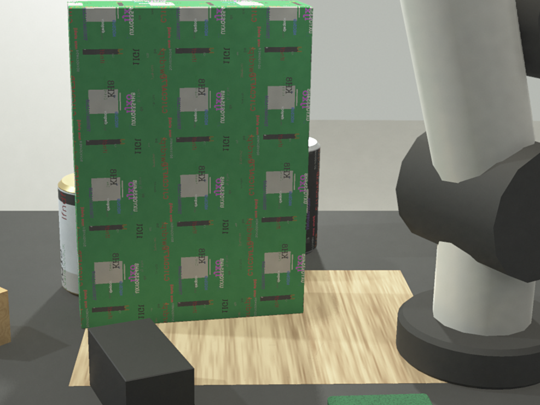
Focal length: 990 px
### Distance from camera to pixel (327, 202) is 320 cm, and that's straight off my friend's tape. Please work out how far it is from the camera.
320 cm

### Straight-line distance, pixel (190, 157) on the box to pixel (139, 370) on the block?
About 18.1 cm

